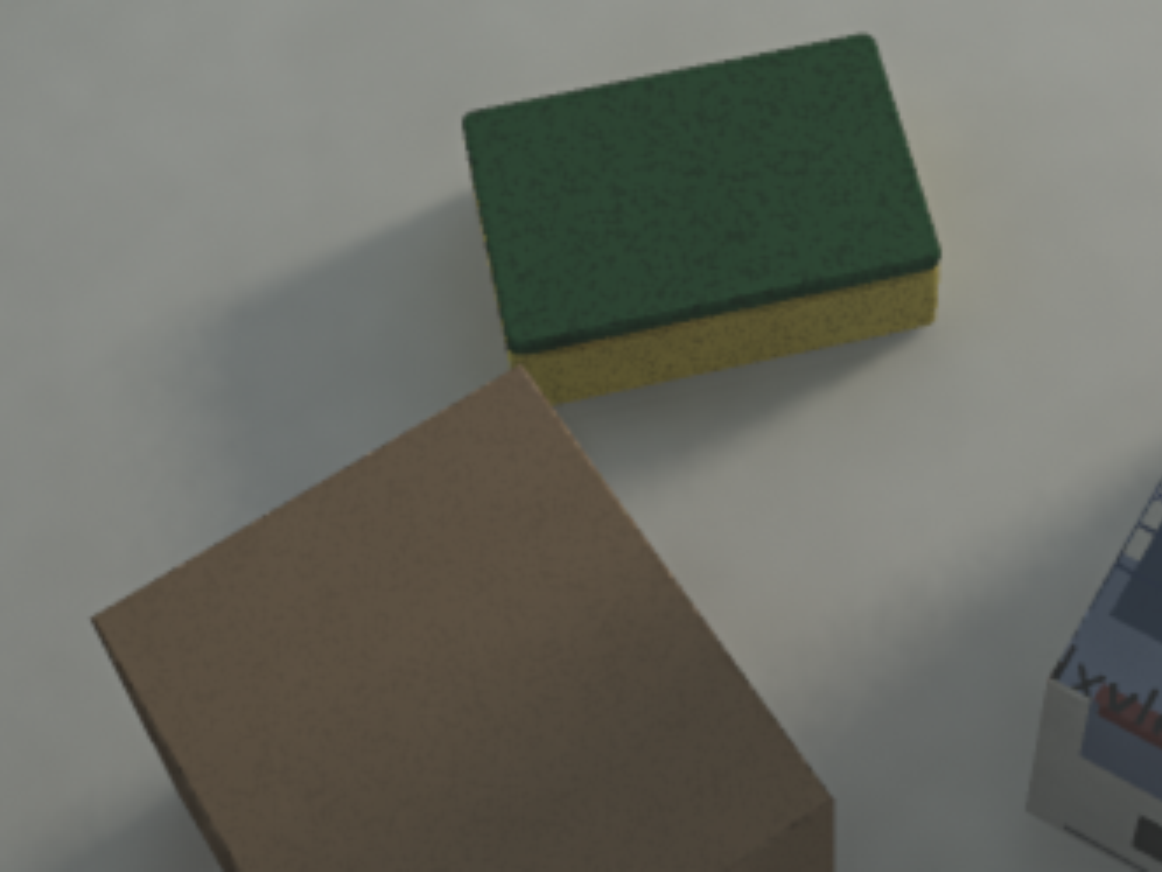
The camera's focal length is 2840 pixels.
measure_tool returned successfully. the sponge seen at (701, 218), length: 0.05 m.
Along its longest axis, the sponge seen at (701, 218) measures 0.05 m.
